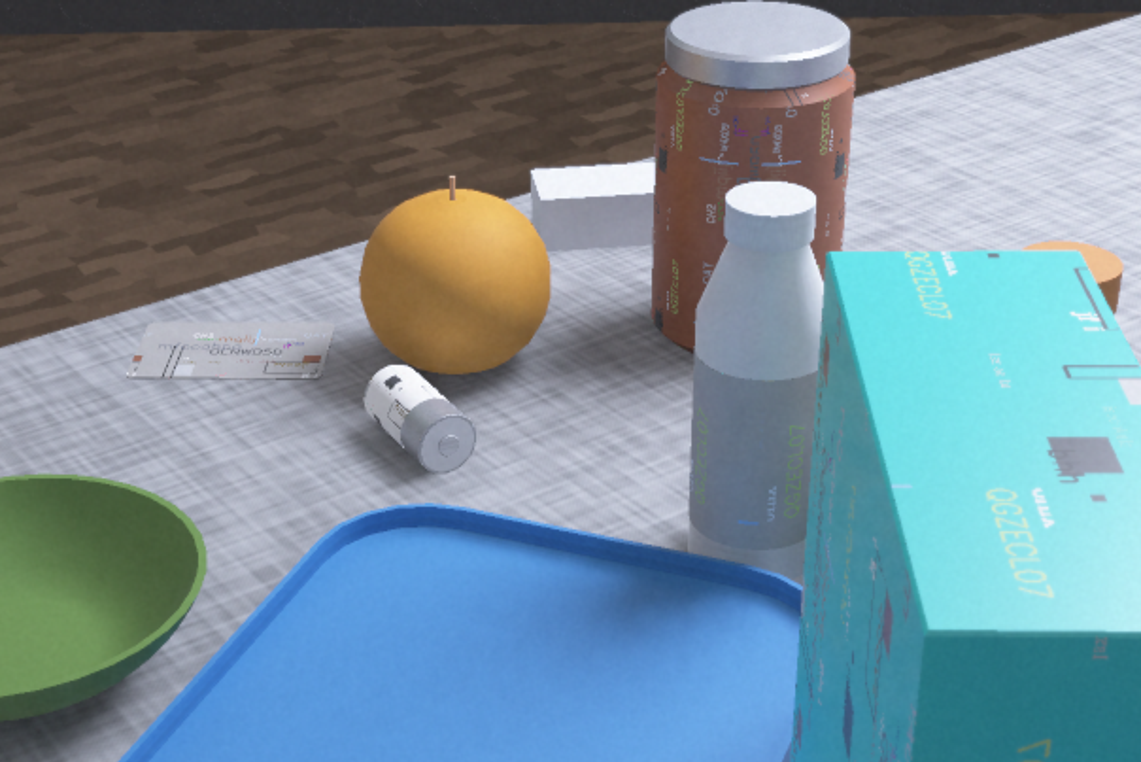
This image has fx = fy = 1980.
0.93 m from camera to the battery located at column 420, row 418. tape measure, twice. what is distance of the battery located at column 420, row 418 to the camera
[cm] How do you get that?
Depth ≈ 93.0 cm, as given
So the depth is 93.0 cm.
